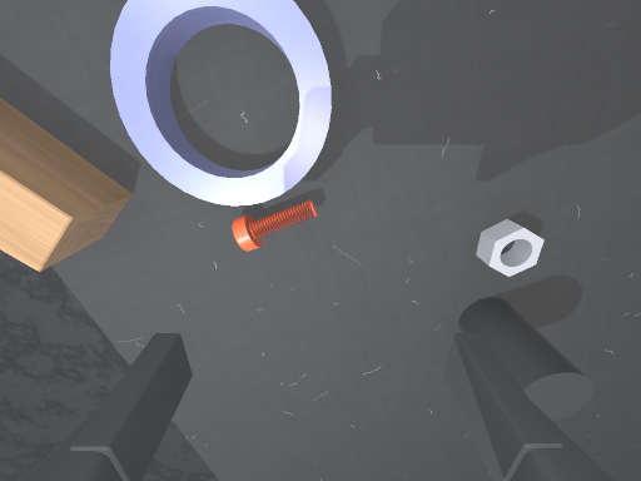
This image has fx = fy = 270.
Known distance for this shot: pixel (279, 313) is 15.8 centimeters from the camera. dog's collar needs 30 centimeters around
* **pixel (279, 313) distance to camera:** 15.8 centimeters
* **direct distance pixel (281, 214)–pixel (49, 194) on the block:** 8.3 centimeters
